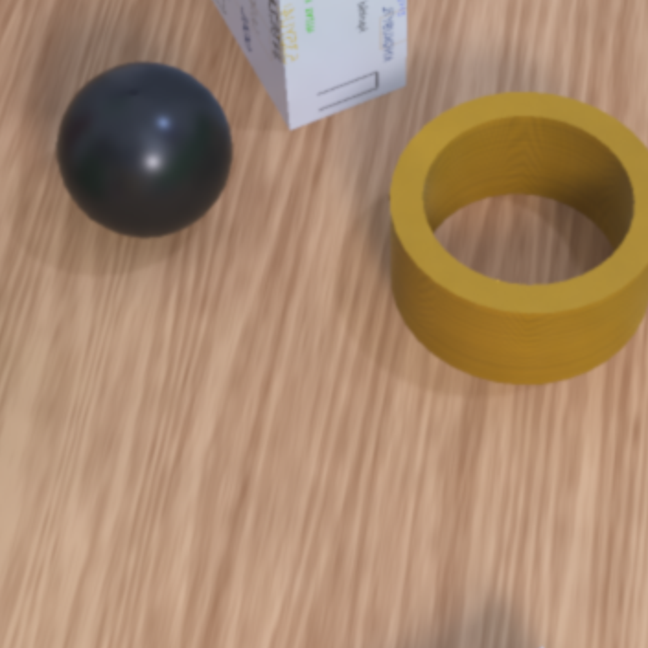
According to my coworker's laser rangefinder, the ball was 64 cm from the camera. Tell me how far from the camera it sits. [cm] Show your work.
Distance = 64.0 cm, as given
Answer: 64.0 cm
